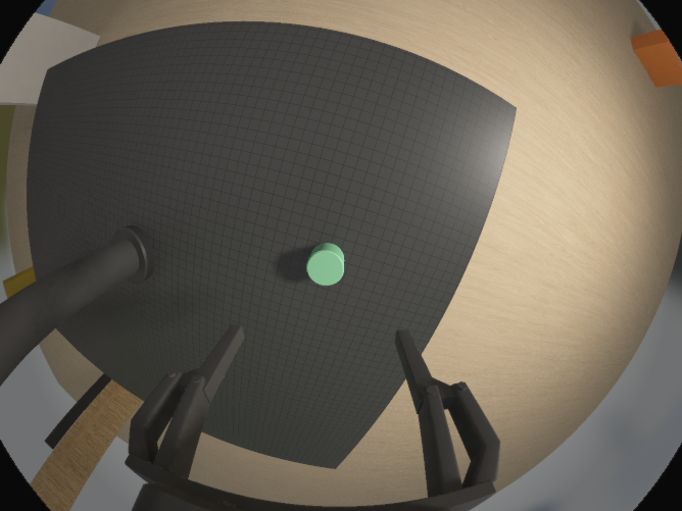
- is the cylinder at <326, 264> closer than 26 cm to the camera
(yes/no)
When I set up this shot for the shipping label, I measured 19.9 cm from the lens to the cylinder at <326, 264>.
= yes
